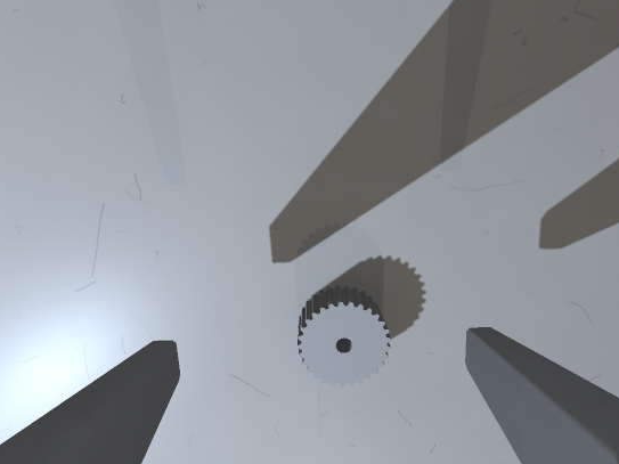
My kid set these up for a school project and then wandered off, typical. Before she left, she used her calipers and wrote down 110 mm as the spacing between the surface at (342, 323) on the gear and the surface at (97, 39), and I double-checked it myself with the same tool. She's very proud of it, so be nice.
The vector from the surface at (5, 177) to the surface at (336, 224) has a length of 105 mm.
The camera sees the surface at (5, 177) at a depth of 120 mm.
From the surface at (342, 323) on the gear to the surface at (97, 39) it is 110 mm.
